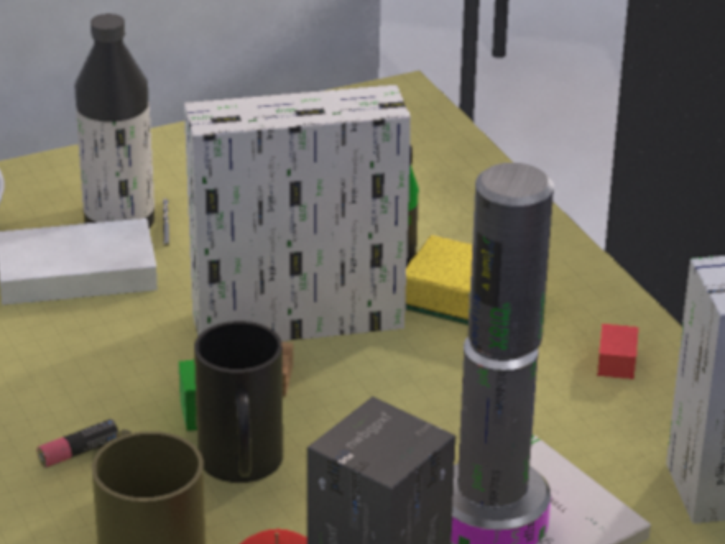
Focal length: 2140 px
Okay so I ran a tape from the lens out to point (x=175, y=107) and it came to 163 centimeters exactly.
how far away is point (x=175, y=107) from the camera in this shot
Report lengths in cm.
163 centimeters.
